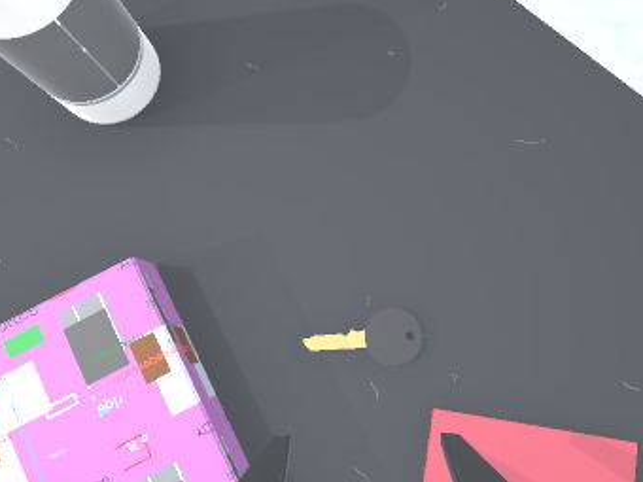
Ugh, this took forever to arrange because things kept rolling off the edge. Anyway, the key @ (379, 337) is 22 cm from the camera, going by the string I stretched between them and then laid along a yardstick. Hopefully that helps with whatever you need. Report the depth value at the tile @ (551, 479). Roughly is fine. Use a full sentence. The distance from the camera to the tile @ (551, 479) is 20 cm.
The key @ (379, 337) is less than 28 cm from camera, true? Yes.
